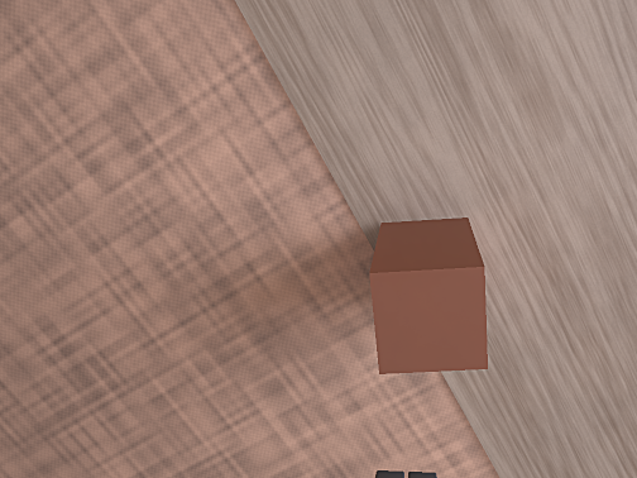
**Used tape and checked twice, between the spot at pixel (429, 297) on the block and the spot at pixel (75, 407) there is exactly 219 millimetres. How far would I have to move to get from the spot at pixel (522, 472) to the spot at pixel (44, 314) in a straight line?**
approximately 262 millimetres

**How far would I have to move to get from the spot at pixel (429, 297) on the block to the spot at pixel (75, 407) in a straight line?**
219 millimetres

